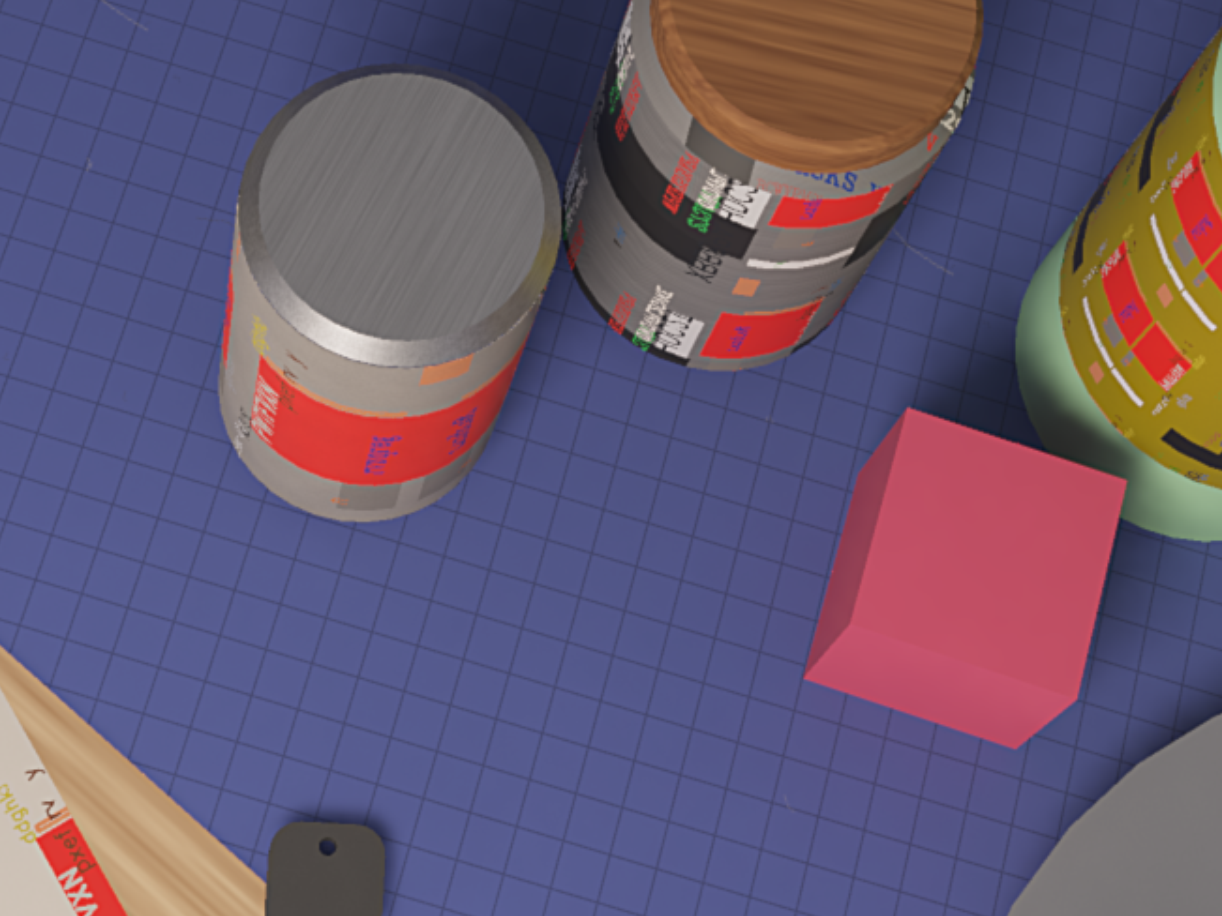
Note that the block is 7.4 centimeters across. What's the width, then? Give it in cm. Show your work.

Real size ~ 7.4 cm, as given
There's nothing to calculate: the width is 7.4 cm.
